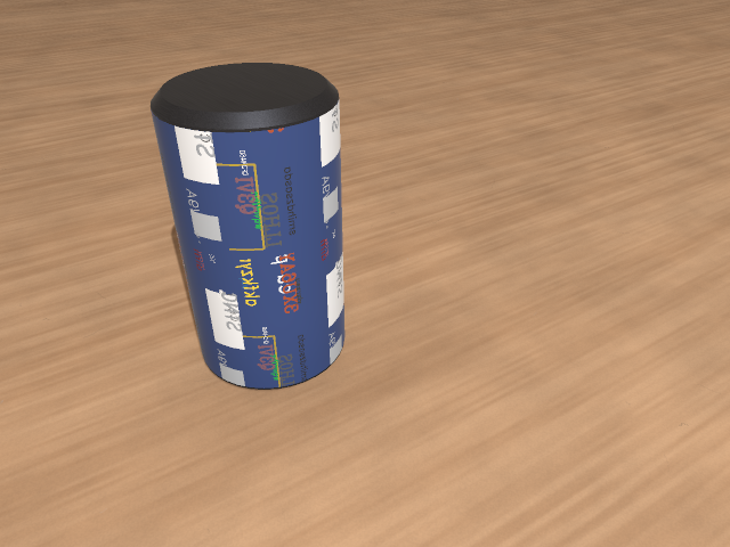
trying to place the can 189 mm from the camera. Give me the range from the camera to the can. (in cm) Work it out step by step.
Actual span: about 6.2 cm
Edge pixels: (176, 228), (342, 224)
Apparent span = sqrt((342 - 176)^2 + (228 - 224)^2) = 166 px
Focal length: about 580 px
Distance from the camera = focal length * actual span / apparent span = 580 * 6.2 / 166 = 21.7 cm
